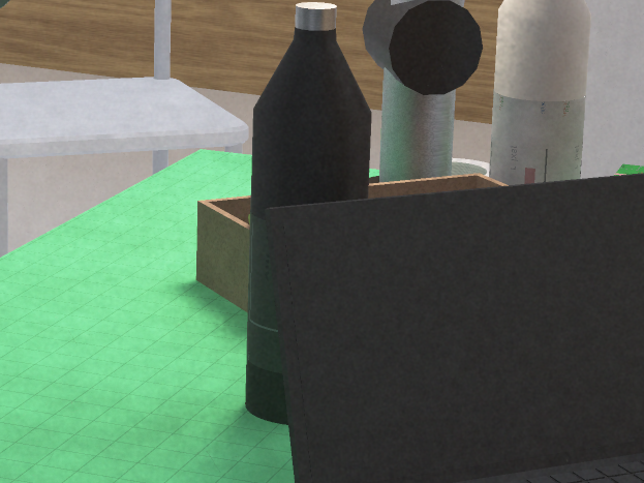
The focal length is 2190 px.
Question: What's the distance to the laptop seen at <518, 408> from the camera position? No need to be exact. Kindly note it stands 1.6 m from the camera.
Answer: 1.6 m

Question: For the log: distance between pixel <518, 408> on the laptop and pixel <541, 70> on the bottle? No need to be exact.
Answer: 0.6 m

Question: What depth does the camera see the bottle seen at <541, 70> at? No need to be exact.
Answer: 2.1 m

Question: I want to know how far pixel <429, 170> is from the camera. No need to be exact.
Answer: 2.3 m

